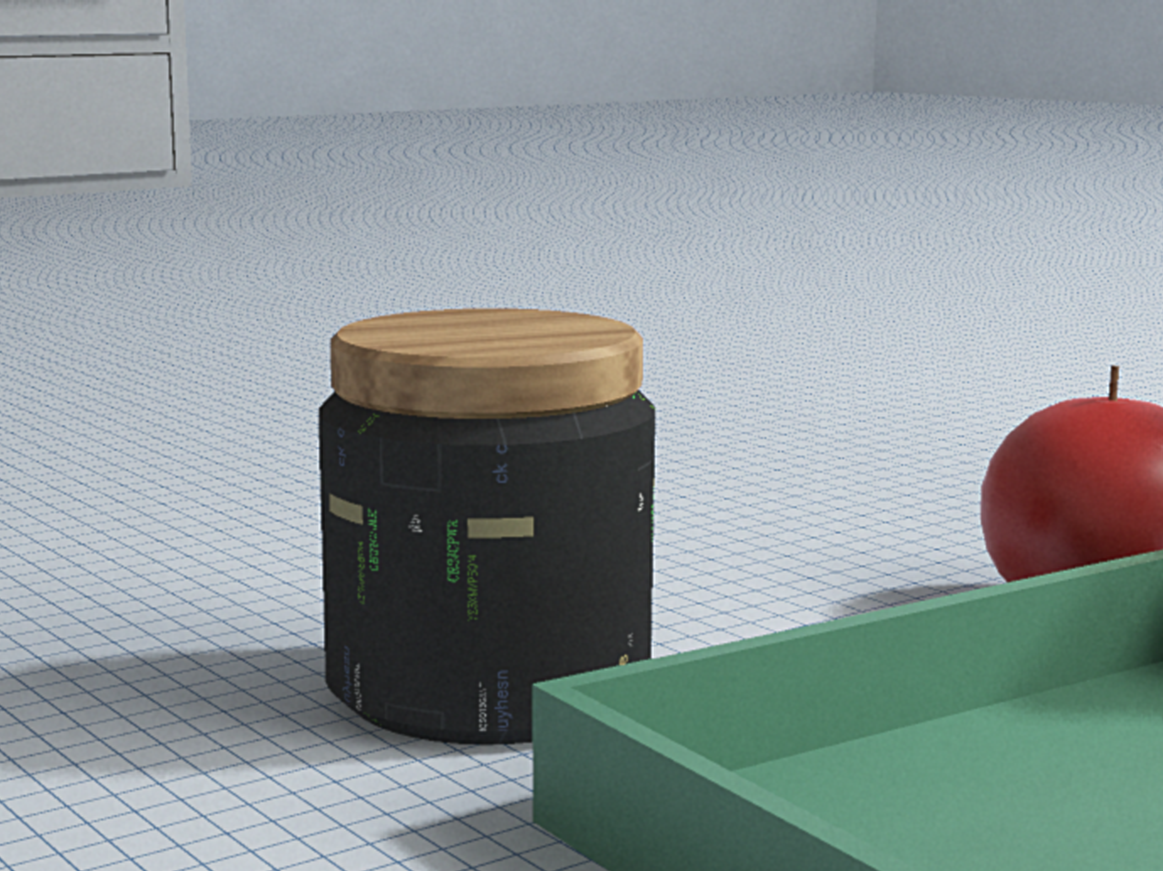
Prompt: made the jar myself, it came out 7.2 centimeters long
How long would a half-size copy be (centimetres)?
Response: 3.6 centimeters.

